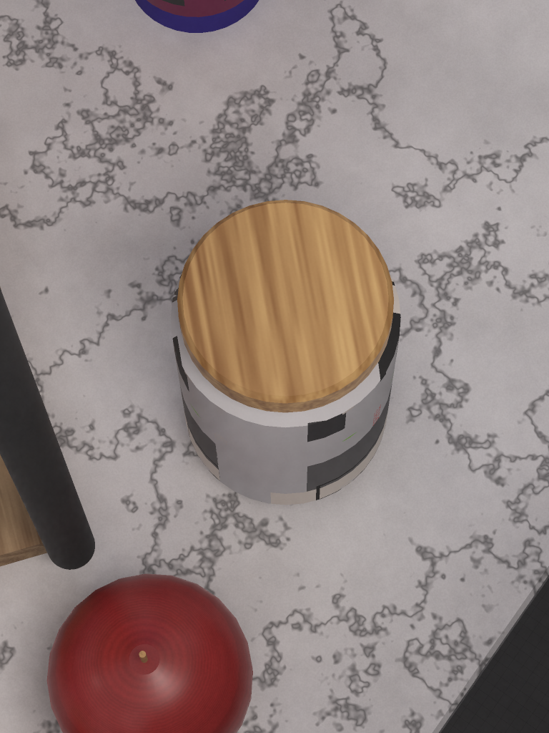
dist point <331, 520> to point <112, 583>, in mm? 106 millimetres
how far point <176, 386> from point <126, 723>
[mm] 165 millimetres
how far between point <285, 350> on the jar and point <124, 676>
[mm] 135 millimetres
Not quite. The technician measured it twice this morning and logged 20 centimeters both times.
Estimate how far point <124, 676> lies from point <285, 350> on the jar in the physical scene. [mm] 200 millimetres
